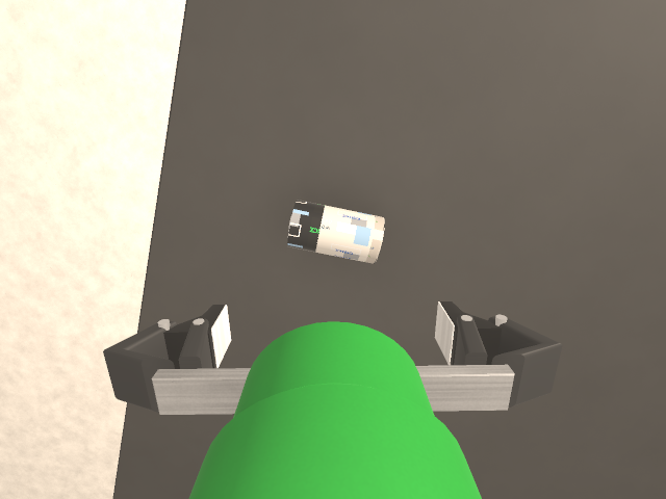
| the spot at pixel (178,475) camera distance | 339 mm |
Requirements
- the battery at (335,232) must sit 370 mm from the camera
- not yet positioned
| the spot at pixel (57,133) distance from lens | 1152 mm |
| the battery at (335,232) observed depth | 224 mm |
